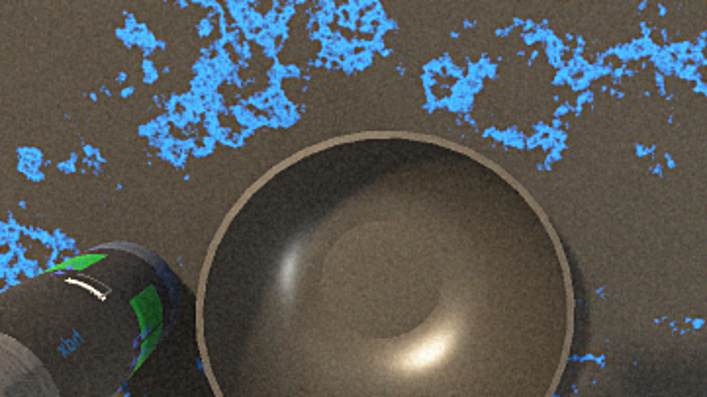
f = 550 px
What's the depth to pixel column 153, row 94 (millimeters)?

approx. 280 mm

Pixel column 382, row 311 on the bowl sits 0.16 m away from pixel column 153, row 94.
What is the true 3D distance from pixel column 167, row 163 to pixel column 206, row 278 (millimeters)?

approx. 82 mm

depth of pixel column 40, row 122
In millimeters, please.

approx. 283 mm

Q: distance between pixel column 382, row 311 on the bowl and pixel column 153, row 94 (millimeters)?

160 mm

